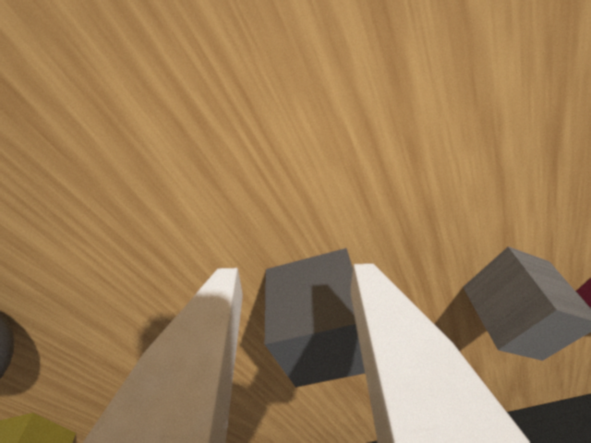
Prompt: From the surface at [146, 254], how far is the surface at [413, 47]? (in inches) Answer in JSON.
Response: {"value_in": 6}

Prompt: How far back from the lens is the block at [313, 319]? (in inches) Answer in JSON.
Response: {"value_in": 6.1}

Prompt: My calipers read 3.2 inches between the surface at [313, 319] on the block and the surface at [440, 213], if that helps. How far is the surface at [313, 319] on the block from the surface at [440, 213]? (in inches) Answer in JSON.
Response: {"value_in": 3.2}

